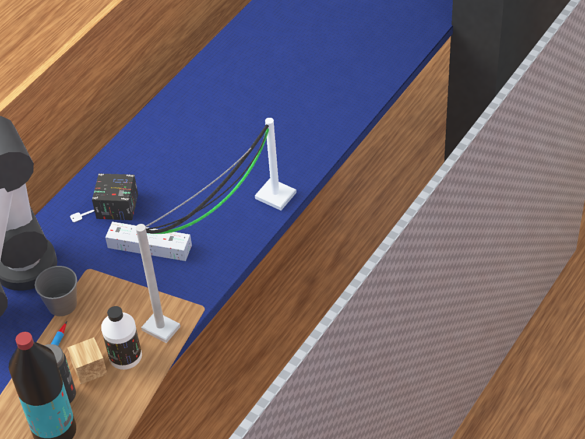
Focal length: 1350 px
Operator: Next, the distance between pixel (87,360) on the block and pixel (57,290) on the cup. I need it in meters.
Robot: Roughly 0.24 meters.
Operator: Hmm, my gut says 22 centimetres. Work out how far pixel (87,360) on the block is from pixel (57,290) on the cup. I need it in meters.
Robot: Roughly 0.24 meters.
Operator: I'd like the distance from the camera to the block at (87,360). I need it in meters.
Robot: Roughly 2.75 meters.
